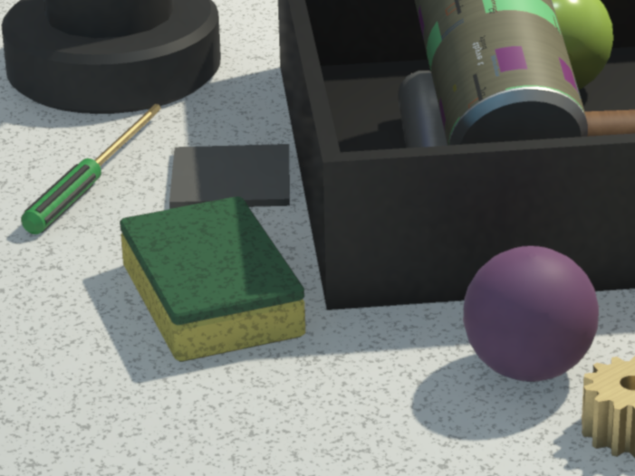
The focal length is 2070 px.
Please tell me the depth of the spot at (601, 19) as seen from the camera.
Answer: 107.8 centimetres
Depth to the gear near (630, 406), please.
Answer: 81.8 centimetres
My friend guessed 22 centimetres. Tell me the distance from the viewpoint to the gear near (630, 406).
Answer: 81.8 centimetres
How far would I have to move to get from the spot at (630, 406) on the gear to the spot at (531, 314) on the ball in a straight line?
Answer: 5.6 centimetres
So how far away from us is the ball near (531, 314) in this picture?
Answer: 84 centimetres
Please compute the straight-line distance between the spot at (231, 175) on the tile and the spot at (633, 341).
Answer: 23.7 centimetres
